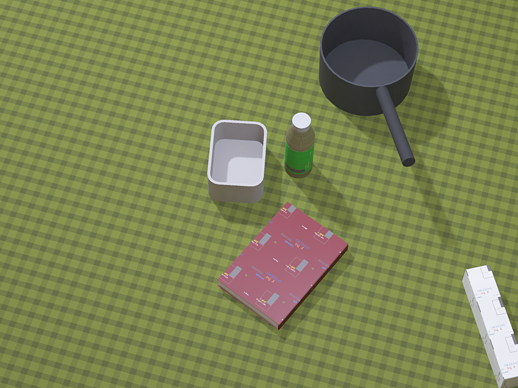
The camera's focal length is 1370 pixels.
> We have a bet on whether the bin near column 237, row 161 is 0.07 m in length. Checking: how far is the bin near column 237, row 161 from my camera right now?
2.35 m
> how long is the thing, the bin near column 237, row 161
0.14 m
